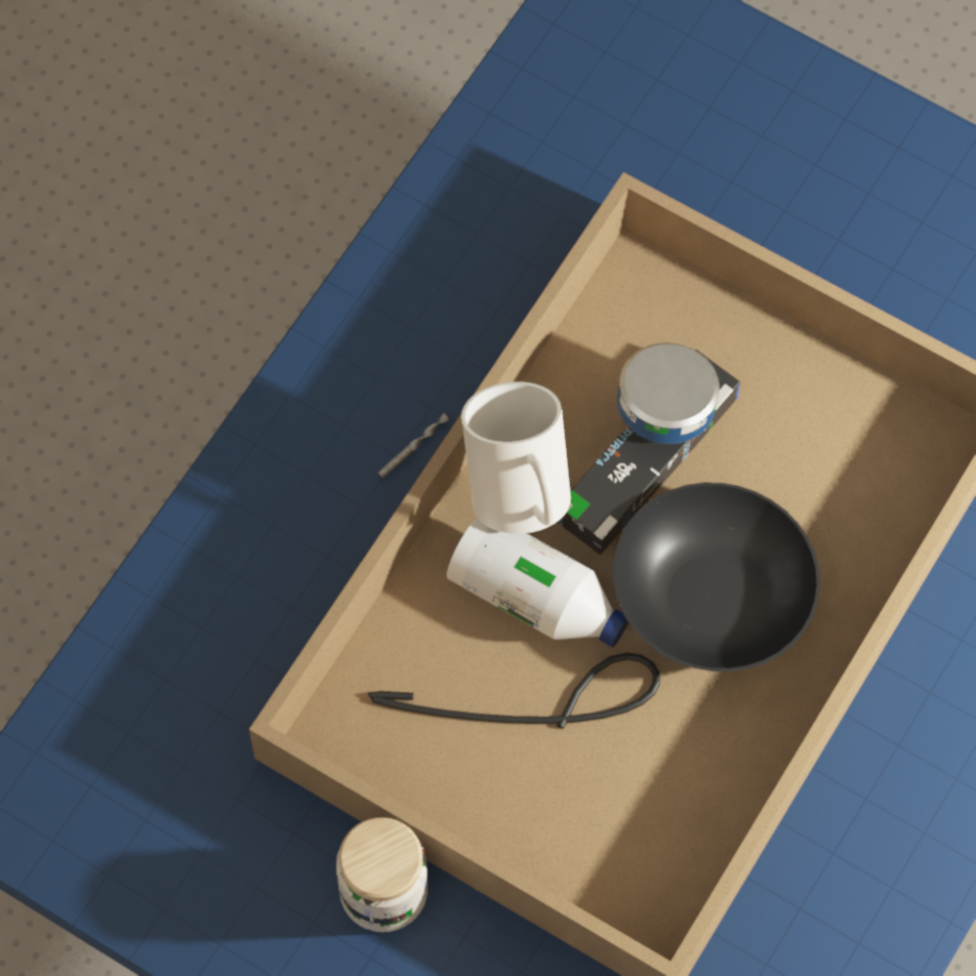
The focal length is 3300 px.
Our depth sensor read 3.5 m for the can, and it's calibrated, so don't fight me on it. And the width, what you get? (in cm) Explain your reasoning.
Distance from the camera ≈ 350.0 cm, as given
Edge pixels: (618, 382), (716, 404)
Size in pixels = sqrt((716 - 618)^2 + (404 - 382)^2) = 100 px
True size = distance from the camera * size in pixels / focal length = 350.0 * 100 / 3300 = 10.6 cm
